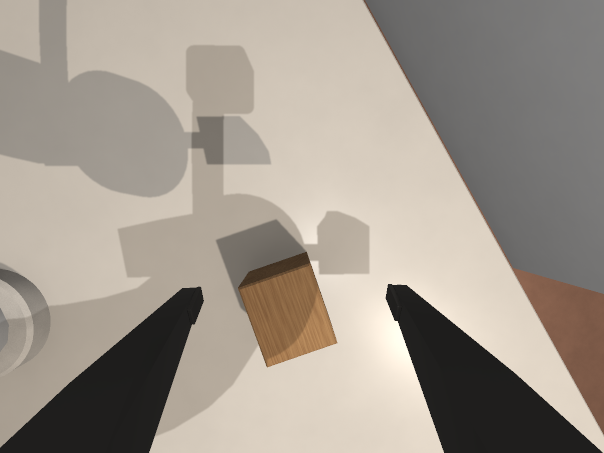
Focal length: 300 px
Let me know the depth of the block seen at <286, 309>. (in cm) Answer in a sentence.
The distance from the camera to the block seen at <286, 309> is 20.9cm.
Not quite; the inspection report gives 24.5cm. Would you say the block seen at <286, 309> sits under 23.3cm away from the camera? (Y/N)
N
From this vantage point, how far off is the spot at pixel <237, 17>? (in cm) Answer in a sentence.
In camera coordinates, the spot at pixel <237, 17> has a depth of 28.7cm.
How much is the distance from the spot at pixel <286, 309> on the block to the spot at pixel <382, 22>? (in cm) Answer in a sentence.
The vector from the spot at pixel <286, 309> on the block to the spot at pixel <382, 22> has a length of 104cm.
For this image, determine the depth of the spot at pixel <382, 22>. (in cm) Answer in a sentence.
The distance between the lens and the spot at pixel <382, 22> is 94.4cm.
